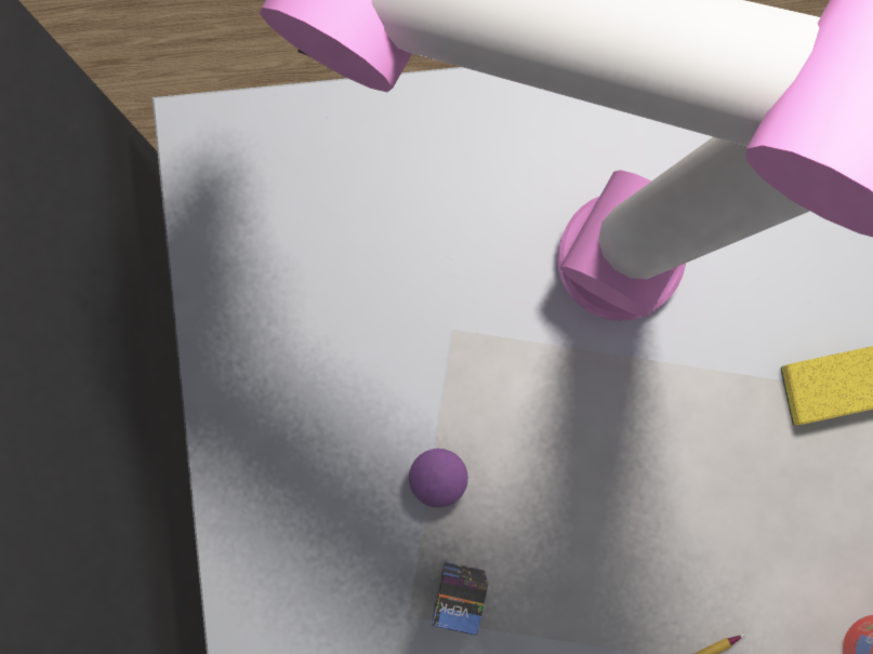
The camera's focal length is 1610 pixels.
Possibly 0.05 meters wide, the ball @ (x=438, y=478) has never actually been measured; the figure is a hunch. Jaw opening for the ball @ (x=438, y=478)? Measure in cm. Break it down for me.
Distance ≈ 151.4 cm
Edge pixels: (409, 478), (467, 478)
Size in the image = 467 - 409 = 58 px
Actual size = distance × size in the image / focal length = 151.4 × 58 / 1610 = 5.5 cm
